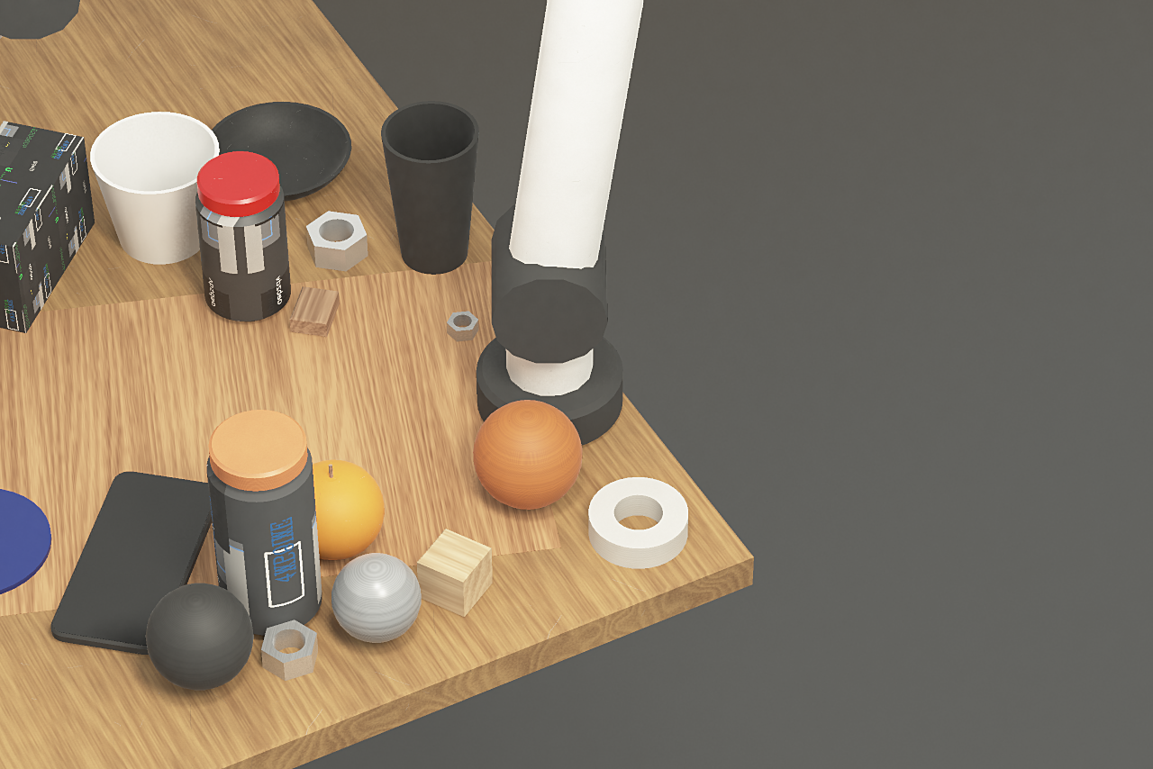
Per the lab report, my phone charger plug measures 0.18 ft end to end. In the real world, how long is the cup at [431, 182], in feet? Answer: 0.4 ft.
